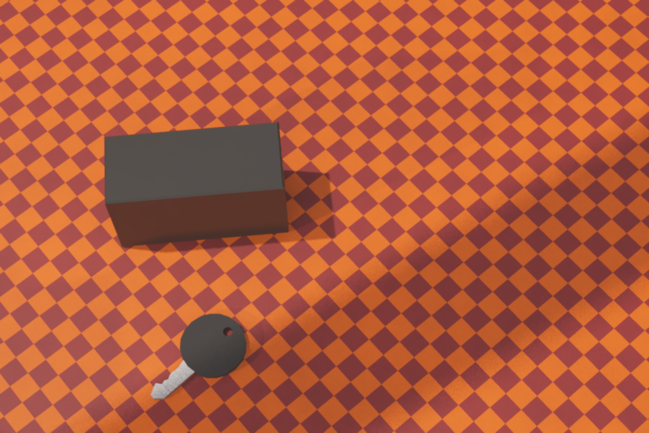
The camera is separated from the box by 48.7 centimeters.
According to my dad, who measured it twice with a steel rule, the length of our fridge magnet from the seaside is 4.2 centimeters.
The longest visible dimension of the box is 7.1 centimeters.
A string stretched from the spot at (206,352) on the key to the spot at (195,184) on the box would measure 6.9 centimeters.
